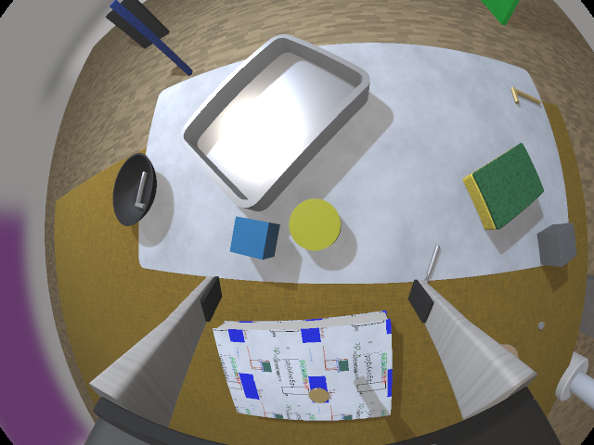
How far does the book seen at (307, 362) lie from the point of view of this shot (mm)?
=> 194 millimeters
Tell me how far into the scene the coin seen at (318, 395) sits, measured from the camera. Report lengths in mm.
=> 186 millimeters
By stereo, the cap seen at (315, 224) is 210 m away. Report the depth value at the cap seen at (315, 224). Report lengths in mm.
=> Roughly 207 millimeters. The 210 m figure must have the wrong number or unit.
